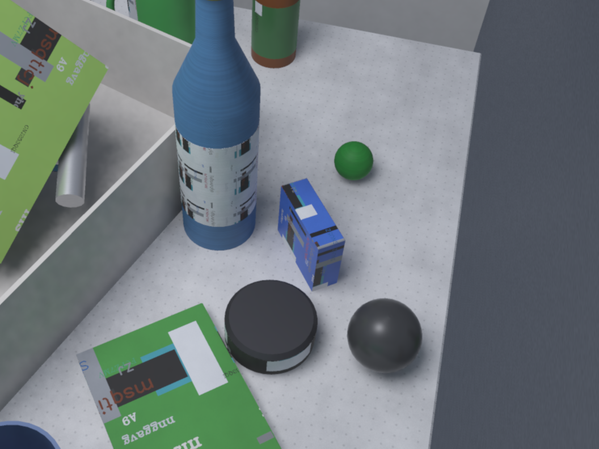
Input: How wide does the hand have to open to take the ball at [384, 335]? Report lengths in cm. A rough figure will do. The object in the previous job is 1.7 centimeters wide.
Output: 6
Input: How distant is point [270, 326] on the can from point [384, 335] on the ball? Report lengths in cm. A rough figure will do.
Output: 10
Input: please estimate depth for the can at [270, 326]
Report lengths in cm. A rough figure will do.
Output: 67
